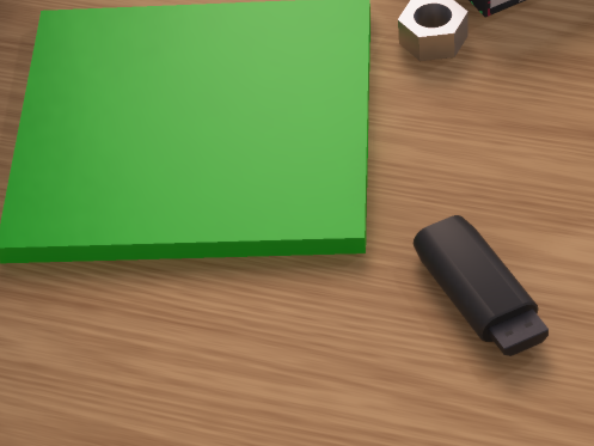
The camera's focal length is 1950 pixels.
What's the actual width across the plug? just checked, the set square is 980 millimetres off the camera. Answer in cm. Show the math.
Distance from the camera ≈ 54.3 cm
Opposite edges: (455, 307), (505, 266)
Apparent size = sqrt((505 - 455)^2 + (307 - 266)^2) = 65 px
Real size = distance from the camera * apparent size / focal length = 54.3 * 65 / 1950 = 1.8 cm
